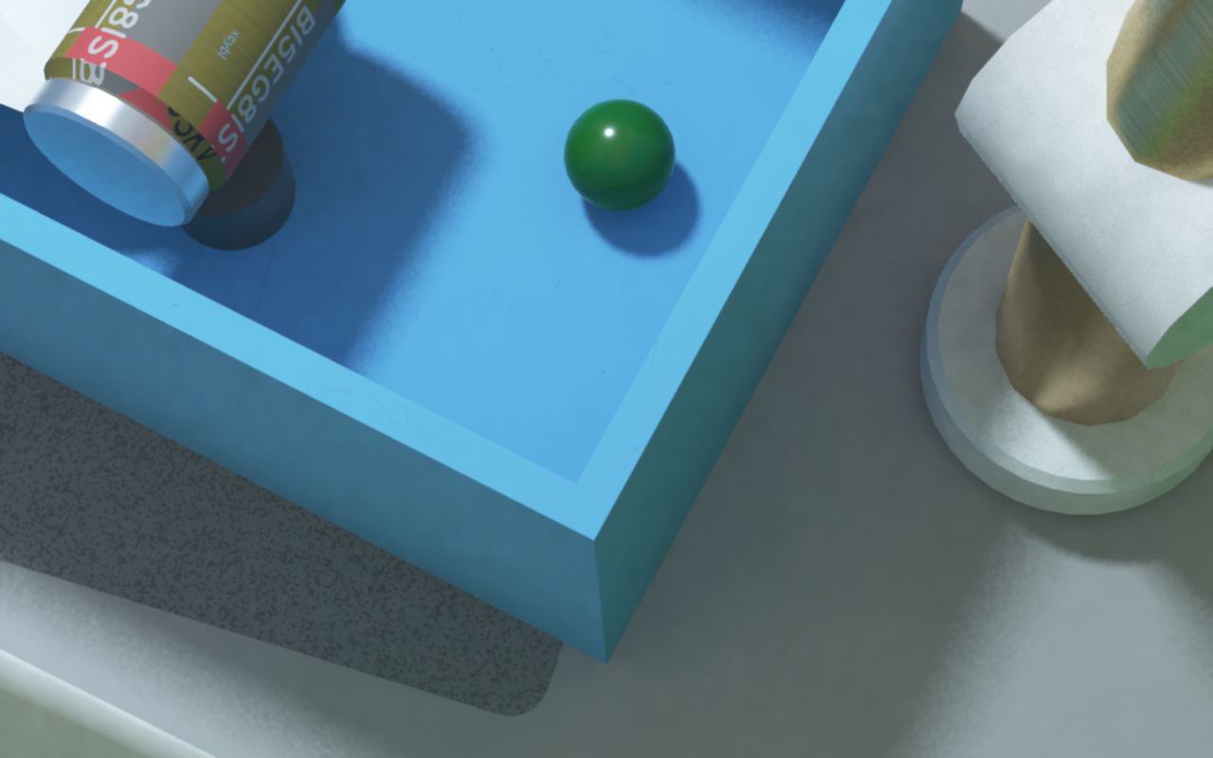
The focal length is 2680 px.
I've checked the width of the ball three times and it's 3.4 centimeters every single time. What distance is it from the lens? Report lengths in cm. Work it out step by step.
Actual size ≈ 3.4 cm (as stated)
Edge pixels: (564, 154), (675, 154)
Size in pixels = 675 - 564 = 111 px
Depth = focal length × actual size / size in pixels = 2680 × 3.4 / 111 = 82.1 cm
